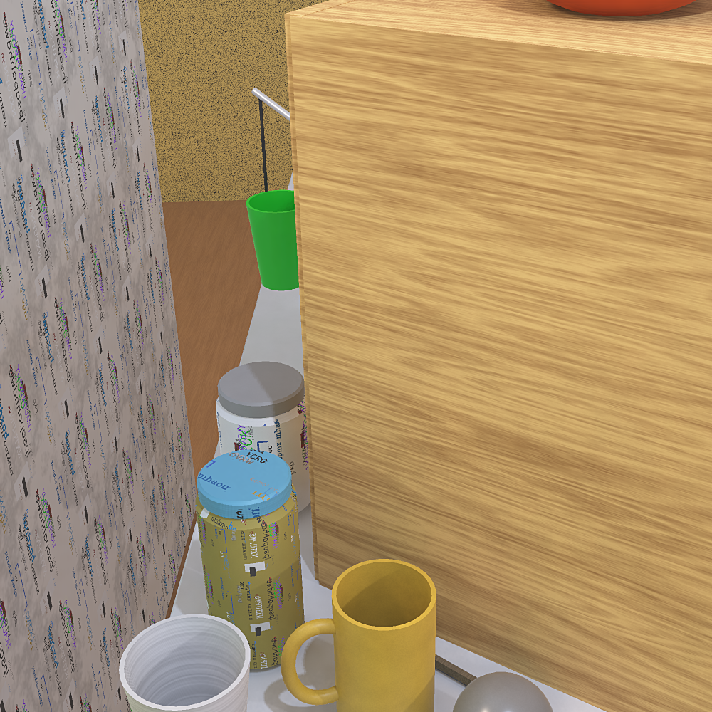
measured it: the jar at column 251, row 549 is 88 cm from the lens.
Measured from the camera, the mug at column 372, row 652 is 82 cm away.
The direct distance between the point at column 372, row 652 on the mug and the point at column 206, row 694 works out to 15 cm.
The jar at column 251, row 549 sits 88 cm from the camera.
